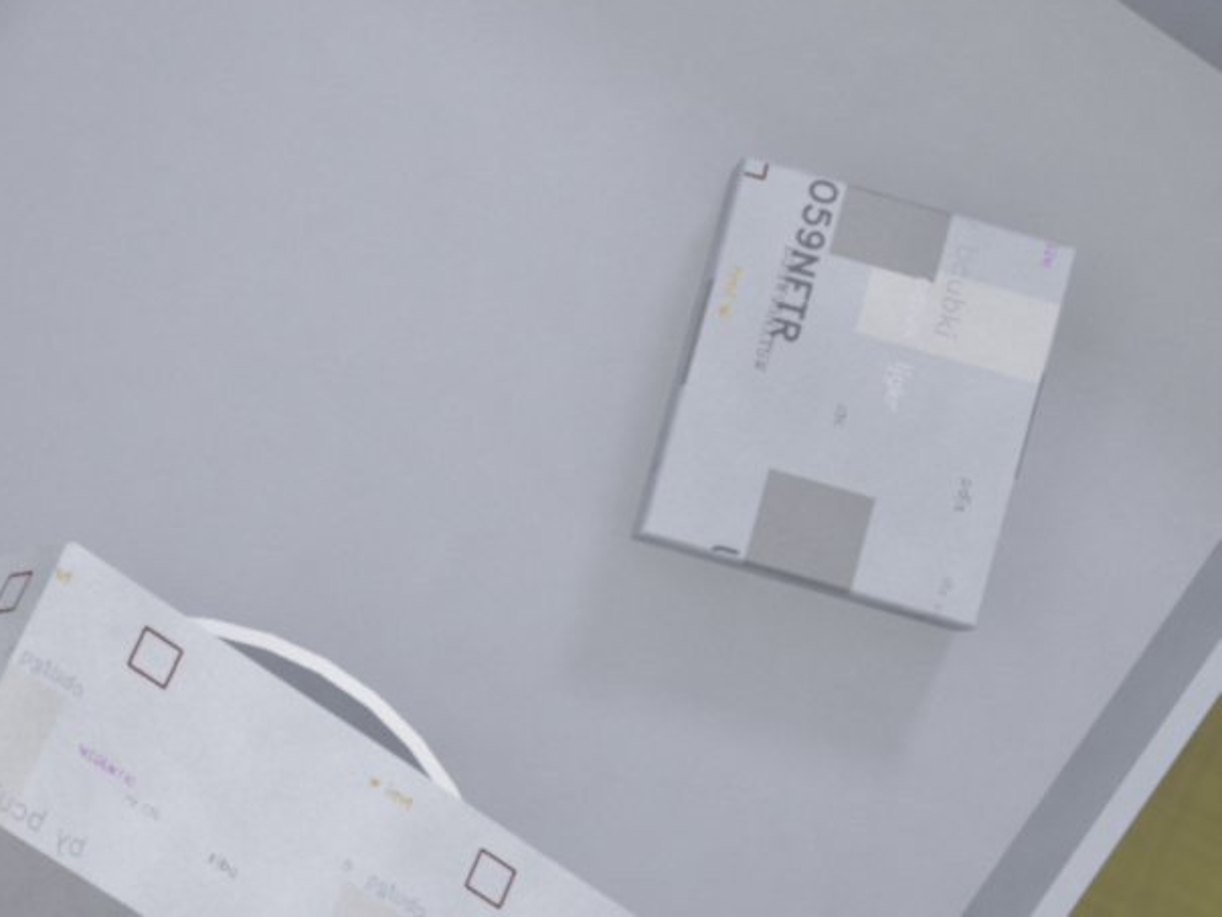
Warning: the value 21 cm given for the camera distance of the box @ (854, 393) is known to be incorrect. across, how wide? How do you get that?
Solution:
Distance from the camera ≈ 93.2 cm
Opposite edges: (682, 346), (1025, 441)
Size in pixels = √((1025 − 682)² + (441 − 346)²) = 356 px
Focal length ≈ 4370 px
Real size = distance from the camera × size in pixels ÷ focal length = 93.2 × 356 ÷ 4370 = 7.6 cm
